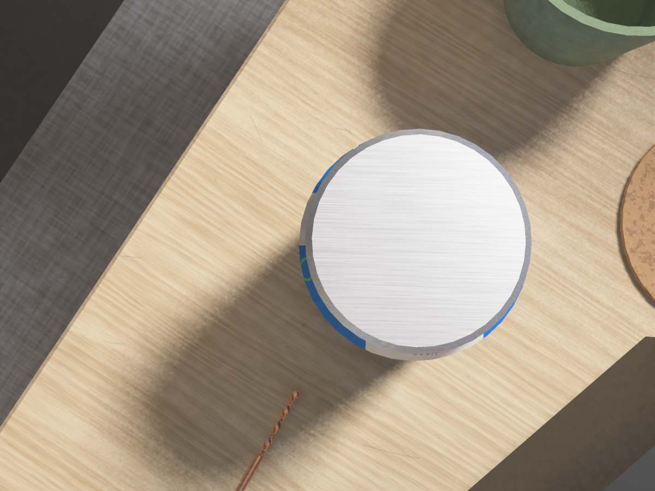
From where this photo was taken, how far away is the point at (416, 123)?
412 mm
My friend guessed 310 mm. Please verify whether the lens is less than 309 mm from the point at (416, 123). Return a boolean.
false
